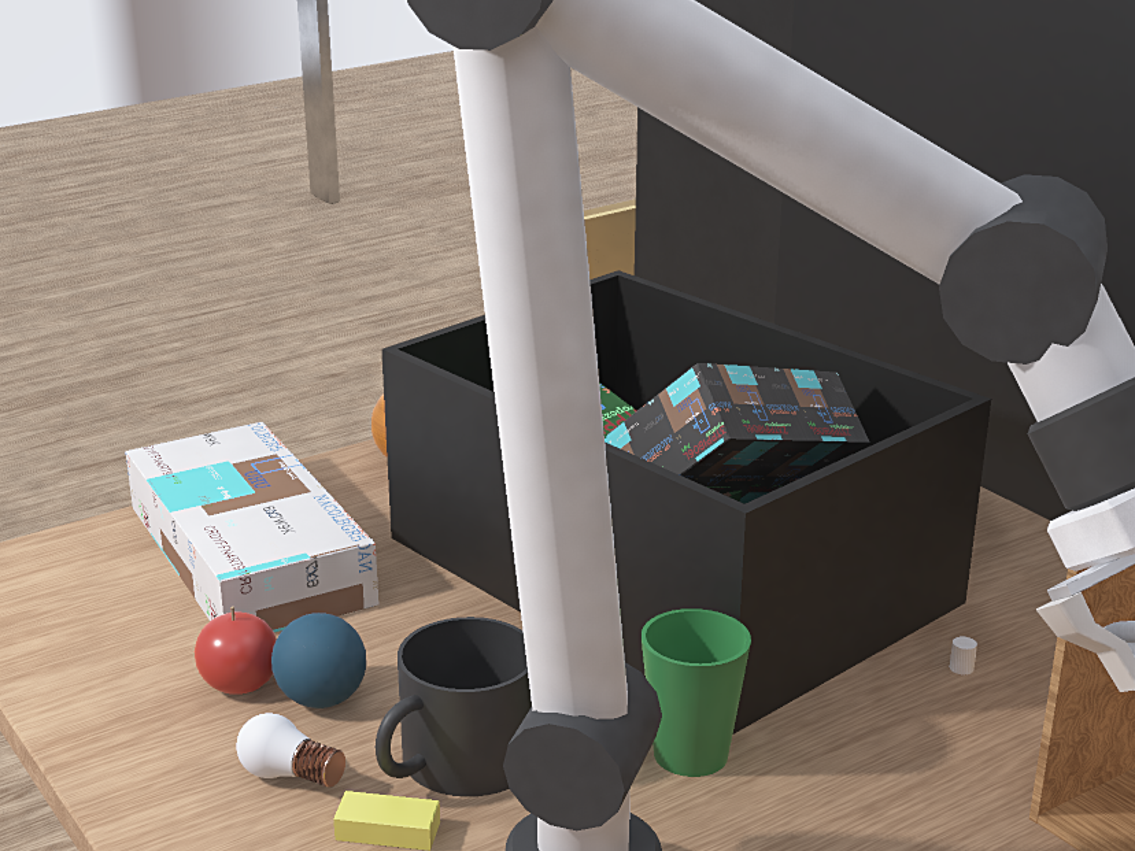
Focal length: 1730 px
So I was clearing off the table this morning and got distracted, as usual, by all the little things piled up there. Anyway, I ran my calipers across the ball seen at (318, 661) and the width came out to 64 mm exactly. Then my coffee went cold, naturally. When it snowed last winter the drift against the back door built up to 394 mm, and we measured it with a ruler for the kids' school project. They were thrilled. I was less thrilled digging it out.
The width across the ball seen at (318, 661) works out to 64 mm.
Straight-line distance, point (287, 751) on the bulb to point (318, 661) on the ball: 81 mm.
